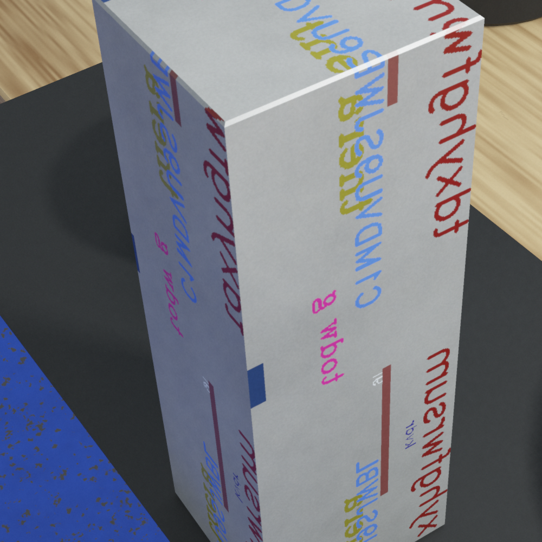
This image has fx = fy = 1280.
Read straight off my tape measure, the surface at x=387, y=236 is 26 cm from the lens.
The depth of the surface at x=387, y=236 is 26 cm.
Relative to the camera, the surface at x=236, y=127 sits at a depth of 22 cm.
